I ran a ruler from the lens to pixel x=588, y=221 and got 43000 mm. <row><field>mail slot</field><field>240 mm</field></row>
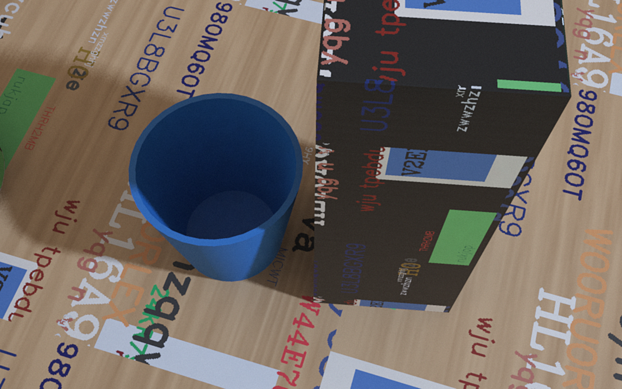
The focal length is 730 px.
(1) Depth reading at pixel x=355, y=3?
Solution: 211 mm.
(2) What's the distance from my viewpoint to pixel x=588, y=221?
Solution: Roughly 395 mm. The 43000 mm figure must have the wrong number or unit.
